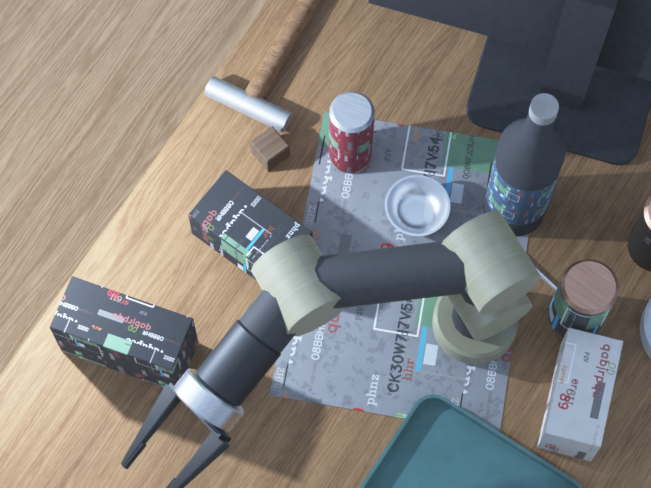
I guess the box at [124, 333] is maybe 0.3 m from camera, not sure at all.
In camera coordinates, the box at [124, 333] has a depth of 1.9 m.
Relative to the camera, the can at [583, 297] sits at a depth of 1.9 m.
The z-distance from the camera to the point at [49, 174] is 2.8 m.
